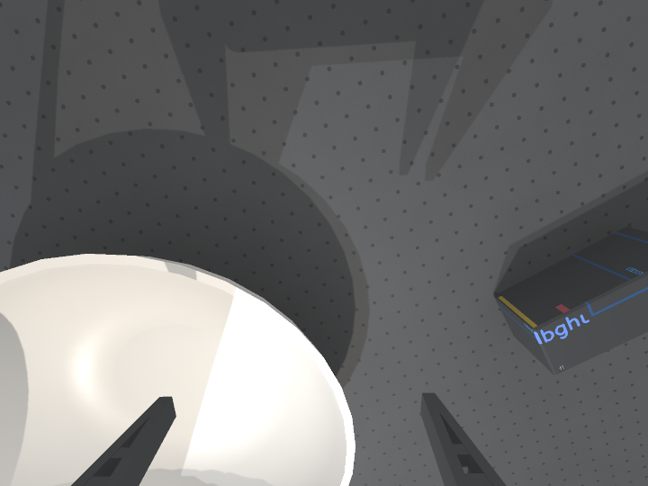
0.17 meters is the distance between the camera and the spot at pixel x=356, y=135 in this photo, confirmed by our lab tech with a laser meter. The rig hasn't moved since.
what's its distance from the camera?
0.17 meters
